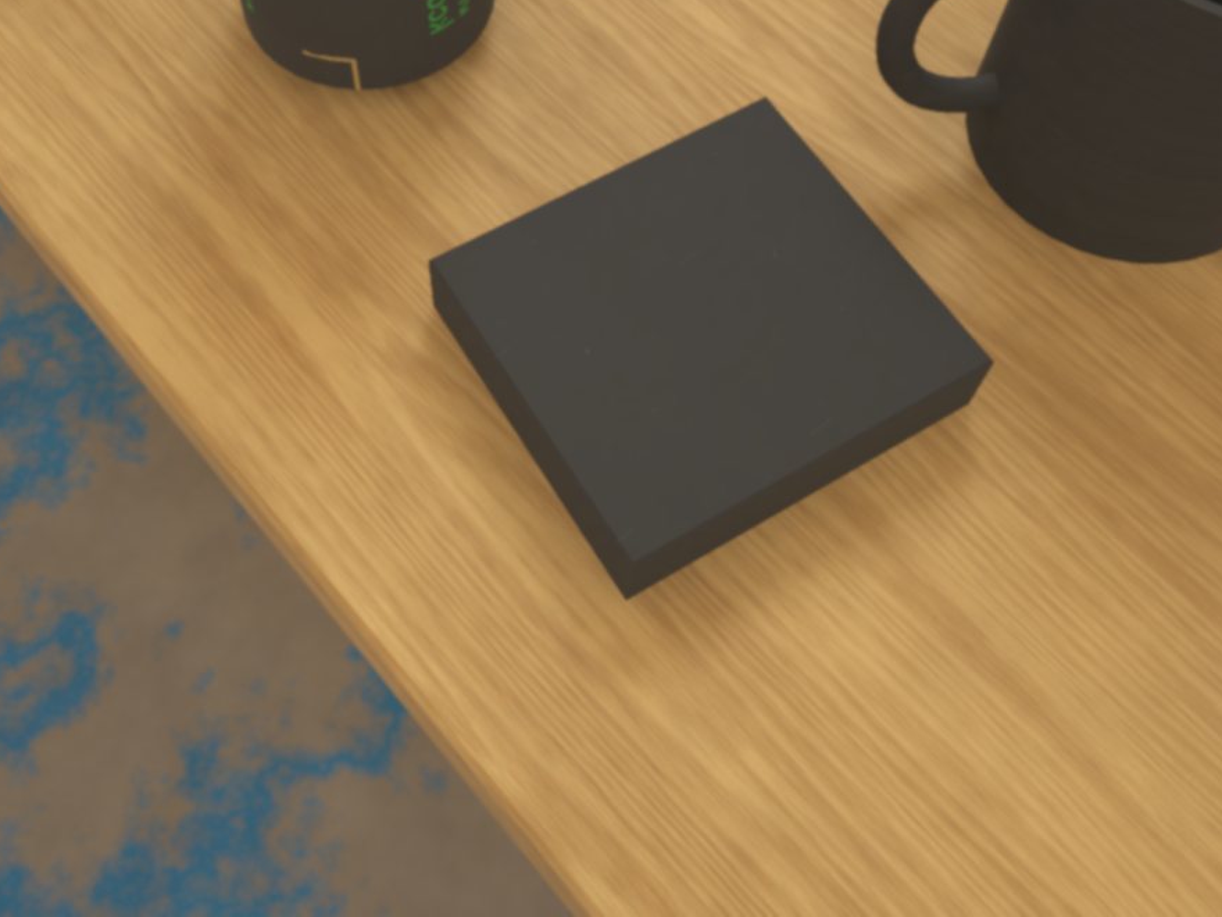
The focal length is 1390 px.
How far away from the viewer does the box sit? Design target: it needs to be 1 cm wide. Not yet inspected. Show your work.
Physical size: about 10.6 cm
Edges: (518, 435), (877, 229)
Size in pixels = sqrt((877 - 518)^2 + (435 - 229)^2) = 414 px
Distance = focal length * physical size / size in pixels = 1390 * 10.6 / 414 = 35.6 cm
